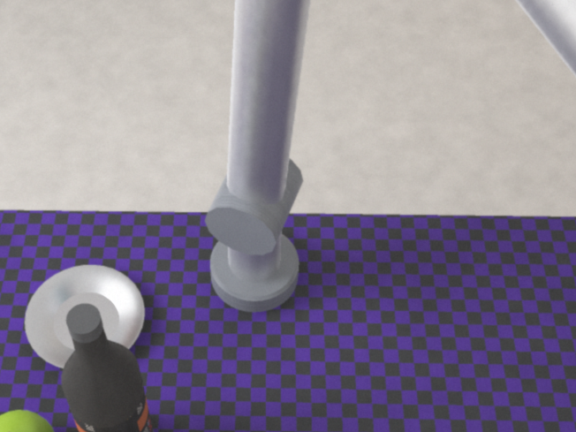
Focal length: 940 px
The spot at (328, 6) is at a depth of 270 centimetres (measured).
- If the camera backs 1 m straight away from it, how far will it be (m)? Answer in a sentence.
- That would be 3.7 m.
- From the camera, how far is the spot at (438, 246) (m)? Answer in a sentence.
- The camera sees the spot at (438, 246) at a depth of 1.229 m.
